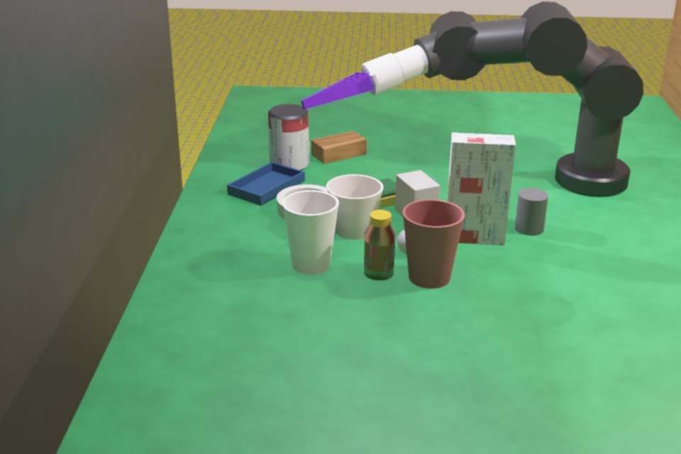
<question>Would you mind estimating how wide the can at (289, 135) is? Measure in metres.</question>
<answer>Approx. 0.07 m.</answer>
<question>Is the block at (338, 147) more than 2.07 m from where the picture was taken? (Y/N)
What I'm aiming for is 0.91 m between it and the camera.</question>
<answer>N.</answer>
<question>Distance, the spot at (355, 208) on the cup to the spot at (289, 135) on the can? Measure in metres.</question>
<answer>Approx. 0.29 m.</answer>
